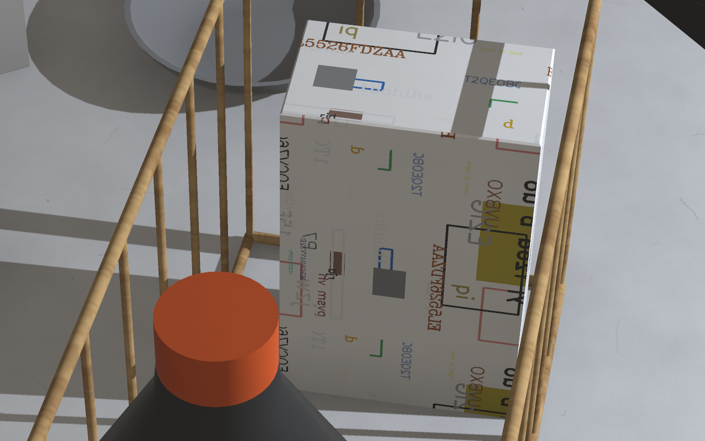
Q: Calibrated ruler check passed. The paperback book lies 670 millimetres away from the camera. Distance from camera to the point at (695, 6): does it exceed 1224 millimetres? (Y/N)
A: Y
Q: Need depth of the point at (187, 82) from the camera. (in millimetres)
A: 783 millimetres
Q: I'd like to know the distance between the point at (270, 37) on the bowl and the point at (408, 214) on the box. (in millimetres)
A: 274 millimetres
